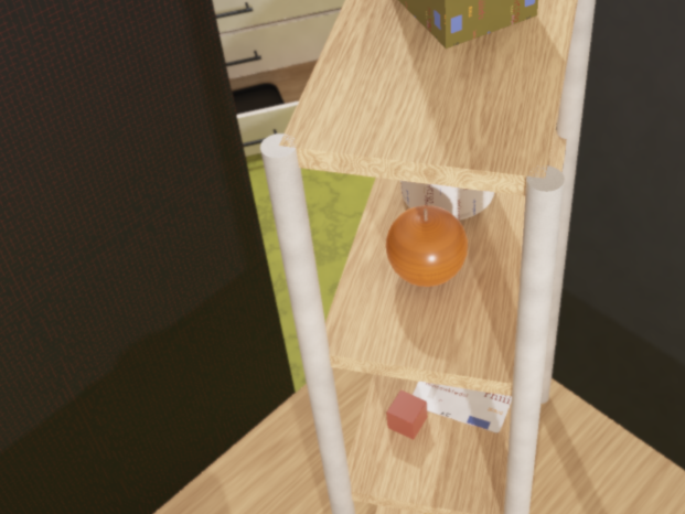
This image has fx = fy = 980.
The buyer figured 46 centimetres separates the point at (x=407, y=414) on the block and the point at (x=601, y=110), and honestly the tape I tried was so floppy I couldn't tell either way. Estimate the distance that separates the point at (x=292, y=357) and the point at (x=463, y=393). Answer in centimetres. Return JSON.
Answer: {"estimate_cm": 121.3}
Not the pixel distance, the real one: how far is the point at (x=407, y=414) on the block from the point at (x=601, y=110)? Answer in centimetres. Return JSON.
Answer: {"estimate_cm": 58.1}
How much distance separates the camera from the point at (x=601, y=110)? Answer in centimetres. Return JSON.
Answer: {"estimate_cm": 124.7}
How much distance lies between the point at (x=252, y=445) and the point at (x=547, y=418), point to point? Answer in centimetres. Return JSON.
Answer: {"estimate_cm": 33.6}
